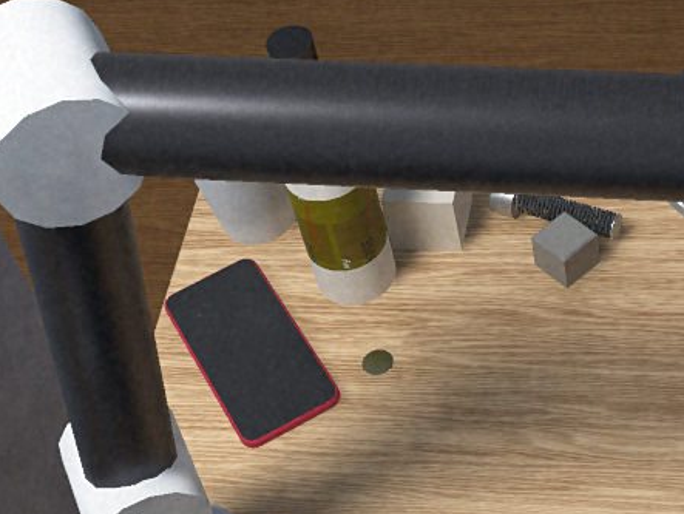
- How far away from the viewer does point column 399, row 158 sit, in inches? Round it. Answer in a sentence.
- In camera coordinates, point column 399, row 158 has a depth of 25 inches.
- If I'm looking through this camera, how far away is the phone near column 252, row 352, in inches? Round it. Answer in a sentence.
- Along the camera's viewing axis, the phone near column 252, row 352 is 43 inches out.
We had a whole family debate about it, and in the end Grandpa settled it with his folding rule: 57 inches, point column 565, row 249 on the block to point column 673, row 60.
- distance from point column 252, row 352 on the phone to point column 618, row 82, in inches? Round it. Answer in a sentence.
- A straight line from point column 252, row 352 on the phone to point column 618, row 82 would be 19 inches long.
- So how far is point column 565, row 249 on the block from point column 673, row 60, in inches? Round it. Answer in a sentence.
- Going straight from point column 565, row 249 on the block to point column 673, row 60 covers 57 inches.
